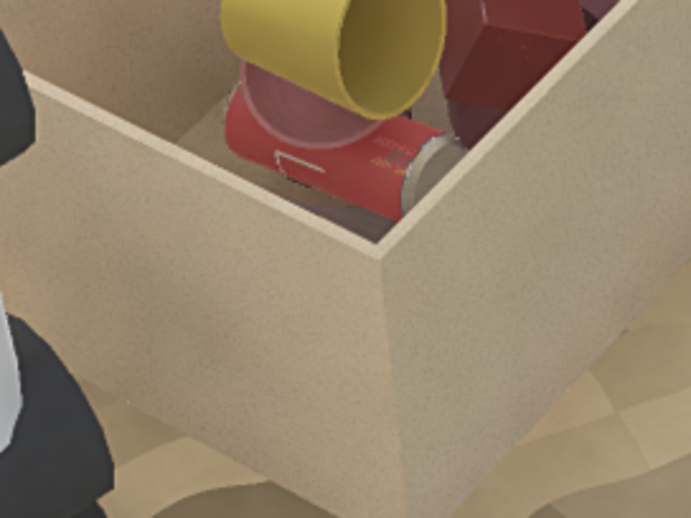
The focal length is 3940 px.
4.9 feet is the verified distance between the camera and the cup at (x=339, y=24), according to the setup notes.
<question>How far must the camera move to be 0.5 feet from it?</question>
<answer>That would be 4.4 feet.</answer>
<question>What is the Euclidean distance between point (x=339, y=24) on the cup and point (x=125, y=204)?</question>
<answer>I get 0.3 feet.</answer>
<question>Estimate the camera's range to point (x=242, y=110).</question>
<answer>The depth is 5.3 feet.</answer>
